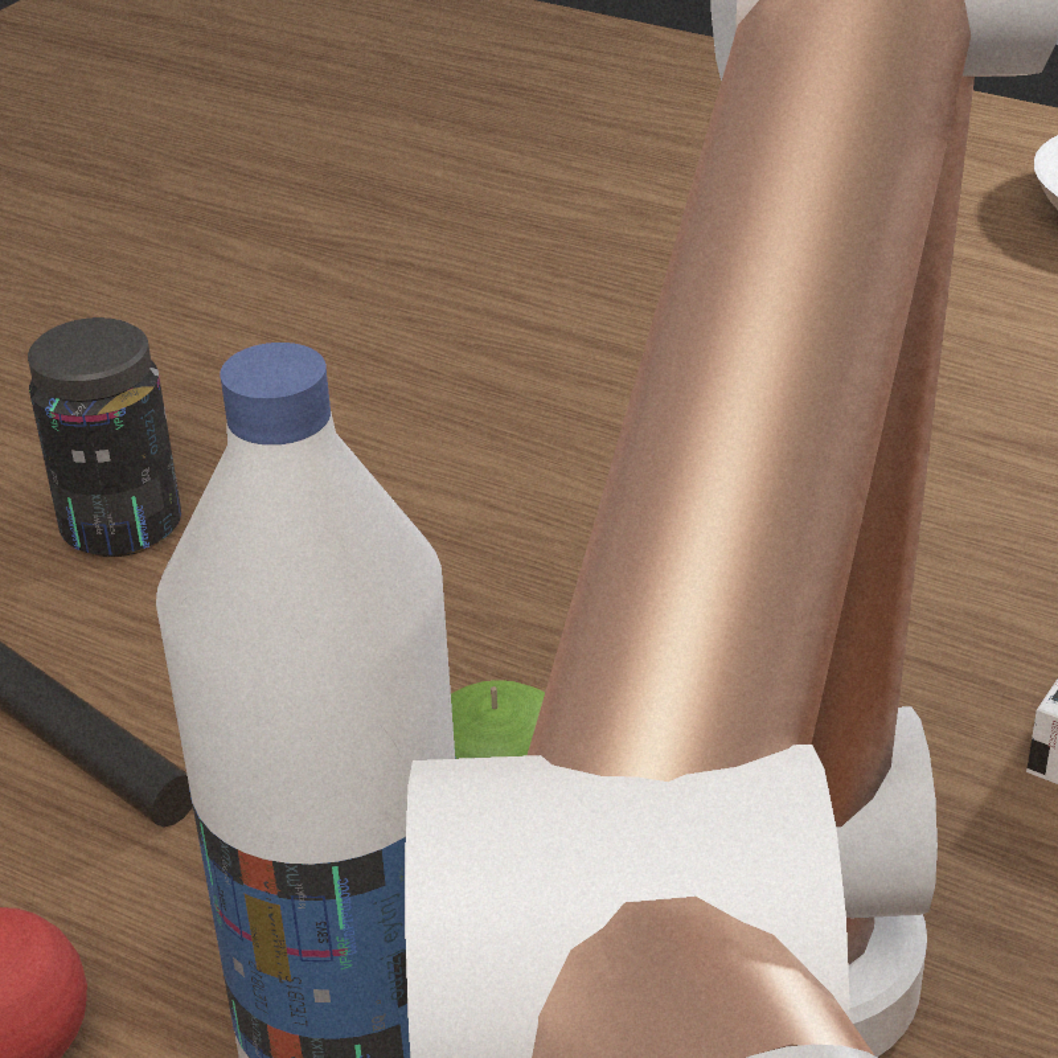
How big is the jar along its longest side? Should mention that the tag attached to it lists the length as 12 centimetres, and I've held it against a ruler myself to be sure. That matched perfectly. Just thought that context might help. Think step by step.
True size ≈ 12.0 cm (given)
There's nothing to calculate: the length is 12.0 cm.
